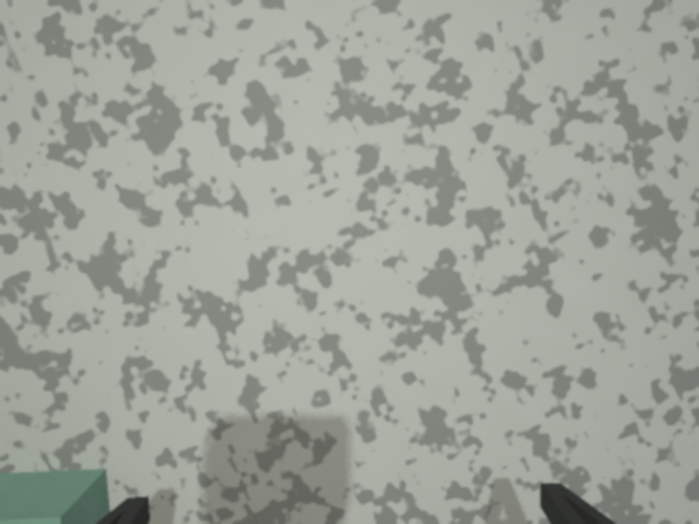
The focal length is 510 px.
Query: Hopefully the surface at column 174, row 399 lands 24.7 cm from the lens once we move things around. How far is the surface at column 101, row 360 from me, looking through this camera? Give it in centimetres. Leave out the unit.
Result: 13.8
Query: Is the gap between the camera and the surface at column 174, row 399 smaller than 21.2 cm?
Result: yep
